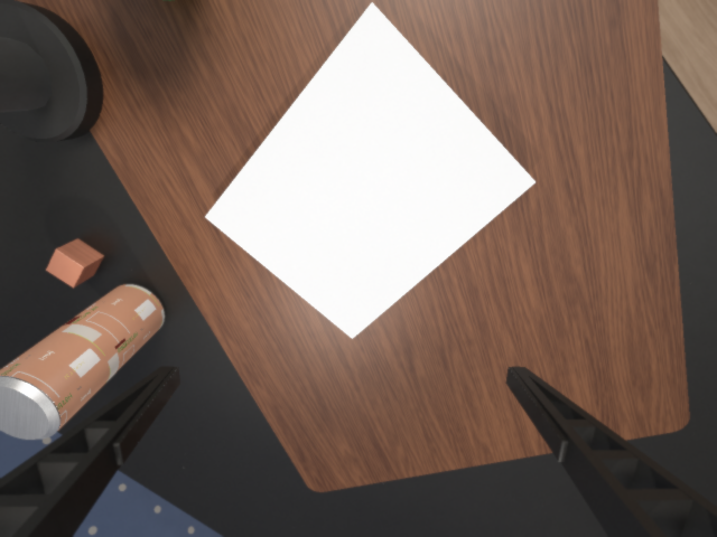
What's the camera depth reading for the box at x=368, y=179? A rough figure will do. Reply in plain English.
That's 11 inches.
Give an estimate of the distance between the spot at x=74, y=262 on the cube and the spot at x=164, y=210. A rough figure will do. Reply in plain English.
Roughly 3 inches.
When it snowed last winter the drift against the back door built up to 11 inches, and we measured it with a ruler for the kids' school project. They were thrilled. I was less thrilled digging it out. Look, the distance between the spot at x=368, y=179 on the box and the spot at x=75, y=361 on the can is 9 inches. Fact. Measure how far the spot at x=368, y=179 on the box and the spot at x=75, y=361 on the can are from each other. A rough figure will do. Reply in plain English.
9 inches
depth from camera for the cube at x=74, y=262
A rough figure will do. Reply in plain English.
Depth: 12 inches.
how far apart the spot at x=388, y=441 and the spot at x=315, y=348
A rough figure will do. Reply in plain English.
It comes to 5 inches.
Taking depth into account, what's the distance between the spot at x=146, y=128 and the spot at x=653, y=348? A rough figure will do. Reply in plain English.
It comes to 17 inches.
